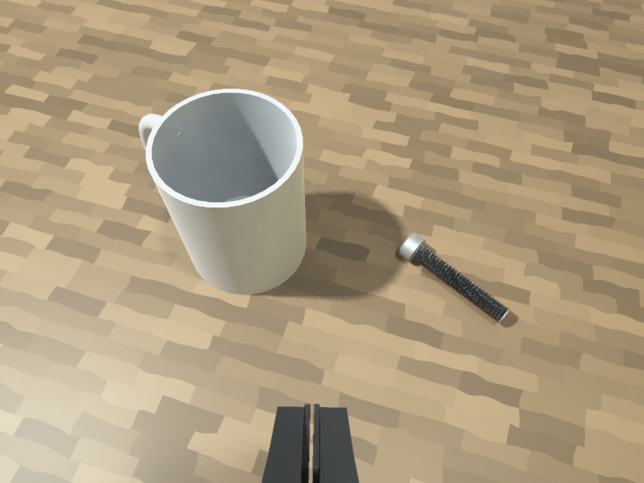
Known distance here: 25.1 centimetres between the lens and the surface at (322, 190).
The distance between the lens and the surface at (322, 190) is 25.1 centimetres.
